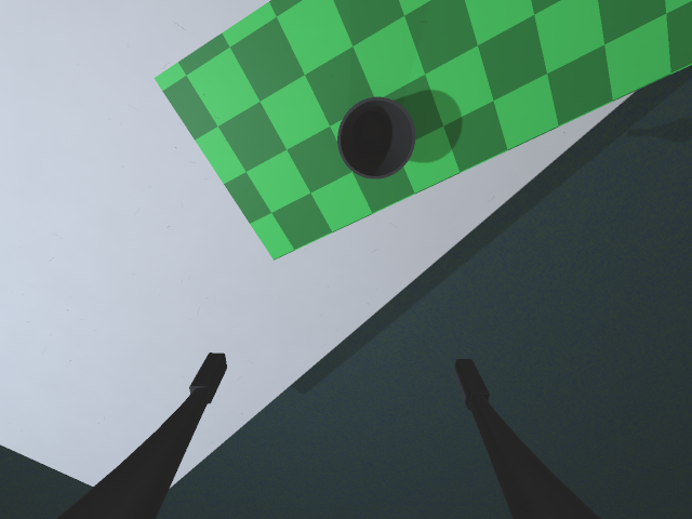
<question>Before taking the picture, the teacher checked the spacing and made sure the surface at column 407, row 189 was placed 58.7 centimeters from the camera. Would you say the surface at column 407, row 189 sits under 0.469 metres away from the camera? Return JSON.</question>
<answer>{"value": false}</answer>
